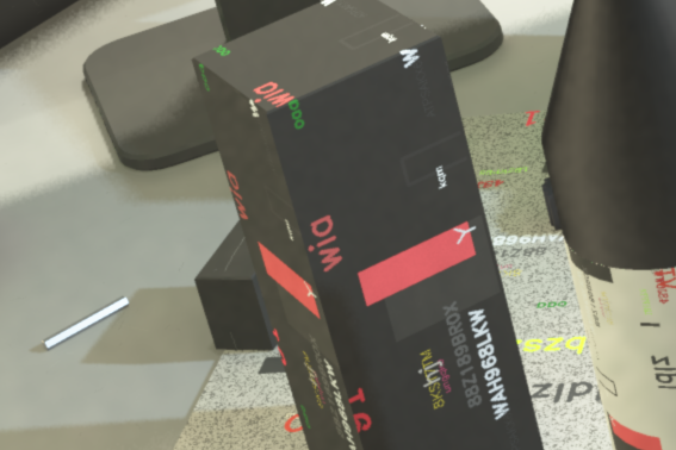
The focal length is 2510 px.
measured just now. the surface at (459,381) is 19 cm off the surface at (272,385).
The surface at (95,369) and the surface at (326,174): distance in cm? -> ~35 cm
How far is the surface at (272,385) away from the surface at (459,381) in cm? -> 19 cm
